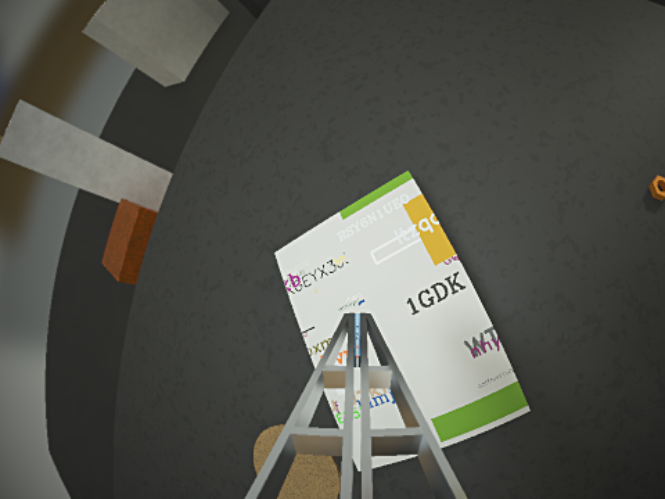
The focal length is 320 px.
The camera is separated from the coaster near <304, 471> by 232 millimetres.
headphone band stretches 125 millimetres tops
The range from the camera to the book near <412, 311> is 202 millimetres.
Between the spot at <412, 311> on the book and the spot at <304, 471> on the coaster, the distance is 178 millimetres.
